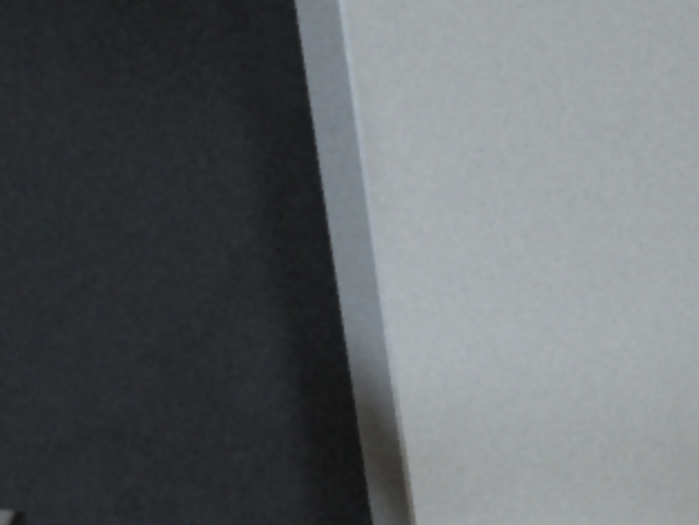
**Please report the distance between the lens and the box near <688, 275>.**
Around 19.6cm.

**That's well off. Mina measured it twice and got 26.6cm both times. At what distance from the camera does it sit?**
26.6cm.

